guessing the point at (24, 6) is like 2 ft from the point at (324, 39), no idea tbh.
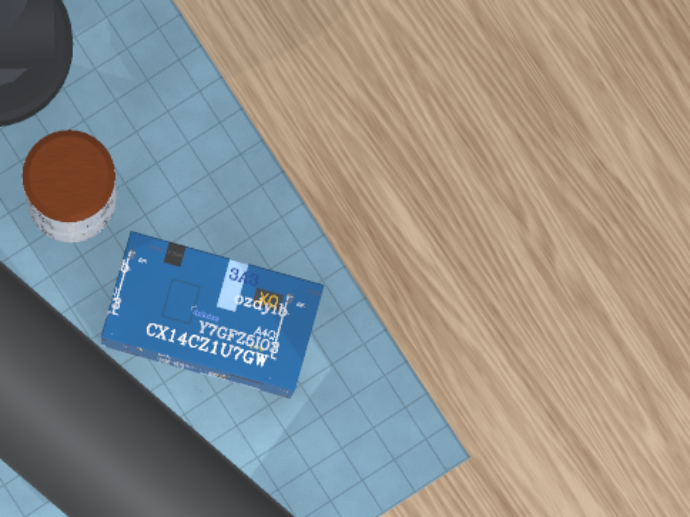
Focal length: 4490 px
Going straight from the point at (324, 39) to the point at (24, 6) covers 3 ft.
